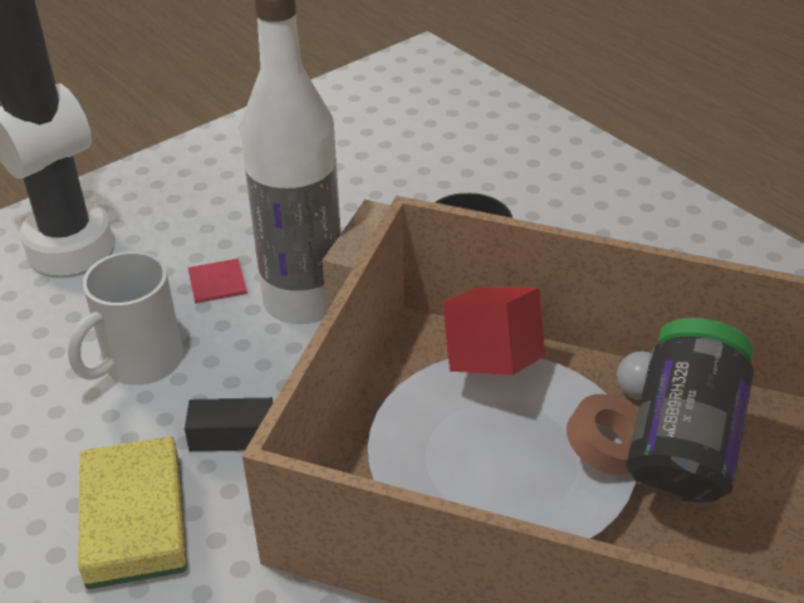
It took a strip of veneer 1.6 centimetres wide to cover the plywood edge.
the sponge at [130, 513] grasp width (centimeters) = 7.3
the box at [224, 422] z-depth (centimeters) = 86.2
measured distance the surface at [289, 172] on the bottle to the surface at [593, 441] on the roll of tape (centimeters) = 31.5
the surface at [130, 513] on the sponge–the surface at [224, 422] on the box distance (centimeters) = 10.4
